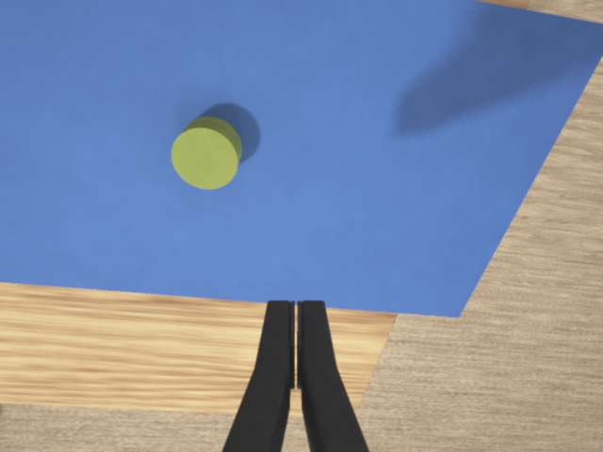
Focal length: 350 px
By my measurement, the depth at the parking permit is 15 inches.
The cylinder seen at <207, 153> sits 7.7 inches from the camera.
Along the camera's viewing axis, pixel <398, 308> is 11.7 inches out.
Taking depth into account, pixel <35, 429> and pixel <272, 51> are 89.6 inches apart.
